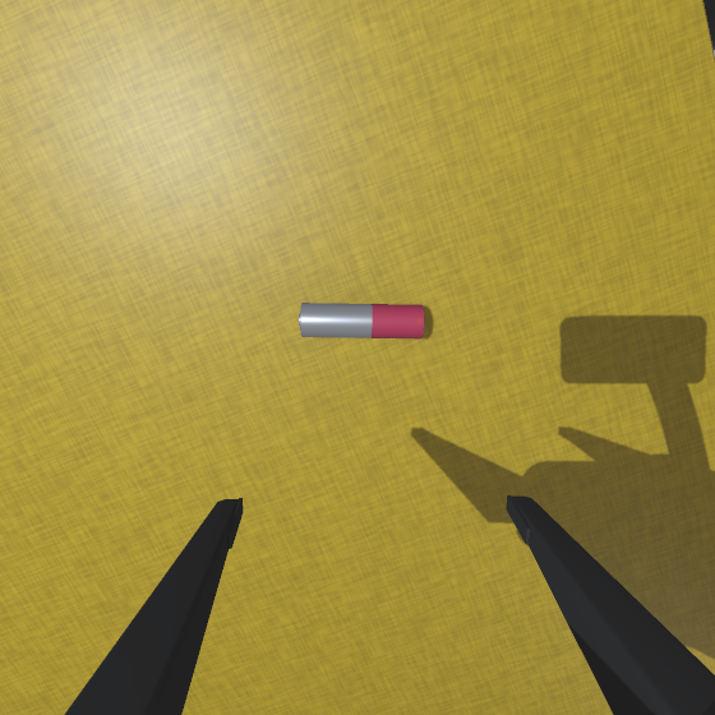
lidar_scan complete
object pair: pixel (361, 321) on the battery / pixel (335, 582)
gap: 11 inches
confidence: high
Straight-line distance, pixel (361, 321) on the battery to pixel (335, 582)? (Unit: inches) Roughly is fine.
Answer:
11 inches
